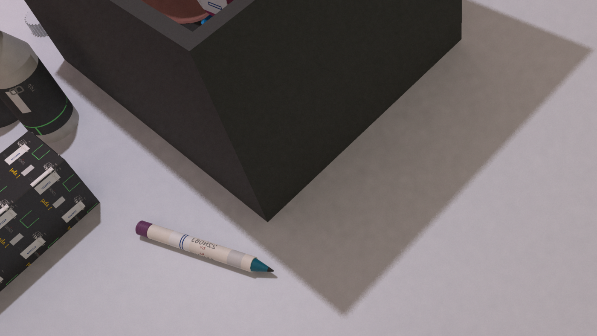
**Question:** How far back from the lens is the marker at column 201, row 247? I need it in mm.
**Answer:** The range from the camera to the marker at column 201, row 247 is 567 millimetres.

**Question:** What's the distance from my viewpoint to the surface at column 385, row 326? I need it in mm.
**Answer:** In camera coordinates, the surface at column 385, row 326 has a depth of 501 millimetres.

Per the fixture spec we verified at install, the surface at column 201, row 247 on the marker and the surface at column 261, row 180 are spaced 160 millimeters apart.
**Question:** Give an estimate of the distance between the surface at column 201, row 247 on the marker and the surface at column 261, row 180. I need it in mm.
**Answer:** Between the surface at column 201, row 247 on the marker and the surface at column 261, row 180, the distance is 160 millimetres.

